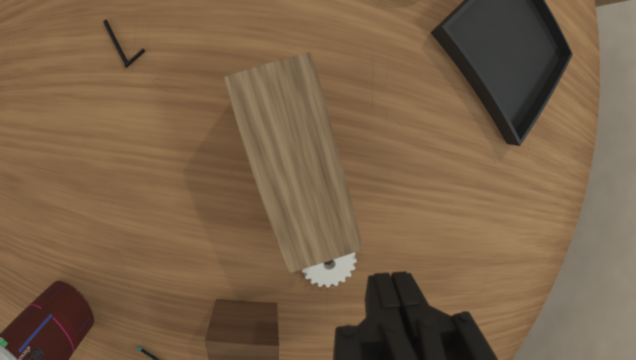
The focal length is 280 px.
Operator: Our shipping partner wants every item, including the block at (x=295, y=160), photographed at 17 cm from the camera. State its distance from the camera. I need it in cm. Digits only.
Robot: 14.2
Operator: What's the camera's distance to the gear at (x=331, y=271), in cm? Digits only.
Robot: 22
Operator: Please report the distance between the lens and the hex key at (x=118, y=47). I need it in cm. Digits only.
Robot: 16
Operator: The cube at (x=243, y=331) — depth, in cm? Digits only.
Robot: 18.5
